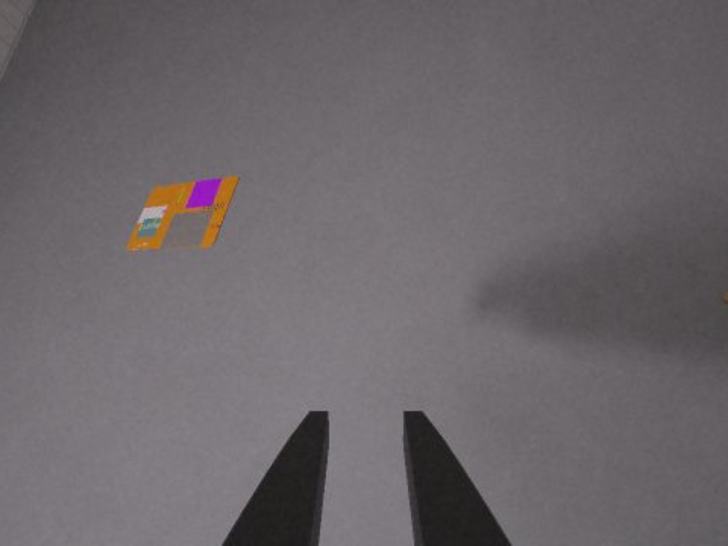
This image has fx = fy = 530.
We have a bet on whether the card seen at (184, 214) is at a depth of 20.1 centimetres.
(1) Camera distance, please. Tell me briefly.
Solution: Roughly 36 centimetres.
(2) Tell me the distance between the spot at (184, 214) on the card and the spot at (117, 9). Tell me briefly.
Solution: Close to 40.3 centimetres.
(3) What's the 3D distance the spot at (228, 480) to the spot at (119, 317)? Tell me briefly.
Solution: About 15.1 centimetres, straight-line.
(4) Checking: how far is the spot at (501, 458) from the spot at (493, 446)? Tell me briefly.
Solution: Just about 0.5 centimetres.
